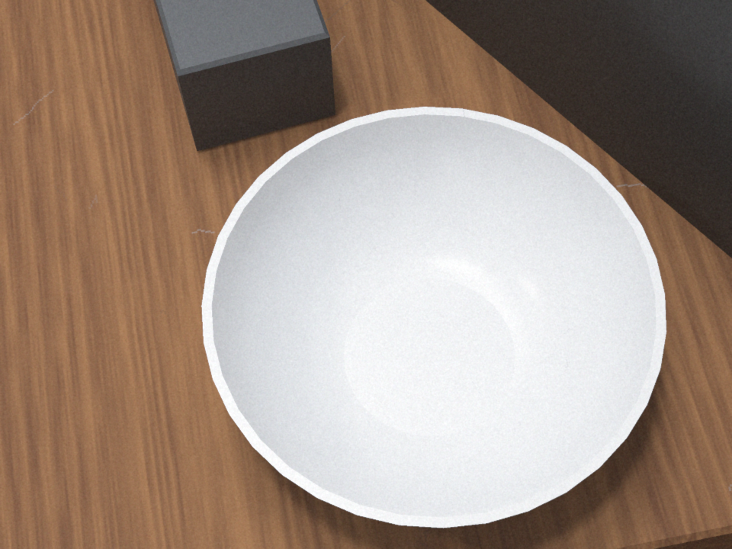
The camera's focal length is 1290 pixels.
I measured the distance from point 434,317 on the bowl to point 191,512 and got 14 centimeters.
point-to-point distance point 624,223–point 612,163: 9.1 centimeters
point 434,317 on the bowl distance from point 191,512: 14 centimeters
